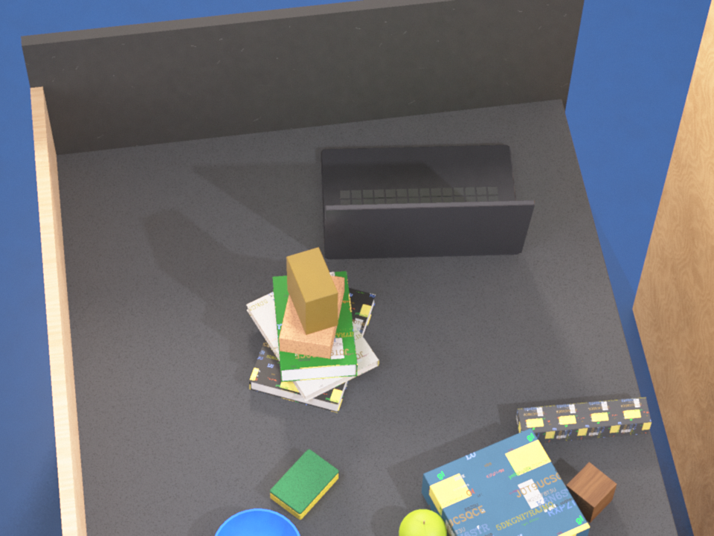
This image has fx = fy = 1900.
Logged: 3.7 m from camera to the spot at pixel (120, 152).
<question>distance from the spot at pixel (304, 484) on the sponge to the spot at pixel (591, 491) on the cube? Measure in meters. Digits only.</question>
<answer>0.49</answer>
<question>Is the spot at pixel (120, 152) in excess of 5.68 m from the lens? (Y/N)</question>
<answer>N</answer>
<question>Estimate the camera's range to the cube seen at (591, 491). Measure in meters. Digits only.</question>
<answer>3.24</answer>
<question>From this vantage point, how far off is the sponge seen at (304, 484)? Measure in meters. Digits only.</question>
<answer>3.28</answer>
